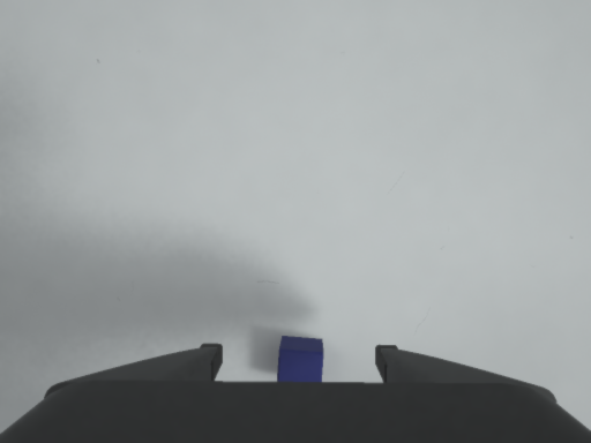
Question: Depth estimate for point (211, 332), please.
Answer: The distance between the lens and point (211, 332) is 180 millimeters.

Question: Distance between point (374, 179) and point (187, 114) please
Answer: Taking depth into account, point (374, 179) and point (187, 114) are 96 millimeters apart.

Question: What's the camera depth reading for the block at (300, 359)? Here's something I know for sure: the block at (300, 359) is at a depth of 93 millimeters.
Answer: The camera depth at the block at (300, 359) is 93 millimeters.

